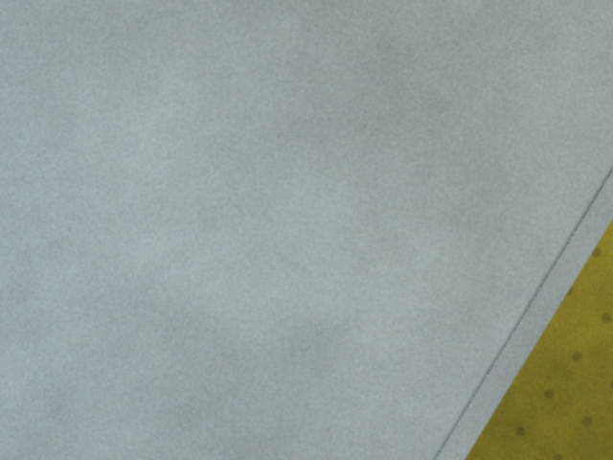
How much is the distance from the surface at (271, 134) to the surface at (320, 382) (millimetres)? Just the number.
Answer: 62
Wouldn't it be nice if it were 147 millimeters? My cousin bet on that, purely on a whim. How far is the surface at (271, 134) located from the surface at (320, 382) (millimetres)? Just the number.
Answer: 62
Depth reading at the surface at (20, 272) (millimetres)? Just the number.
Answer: 236
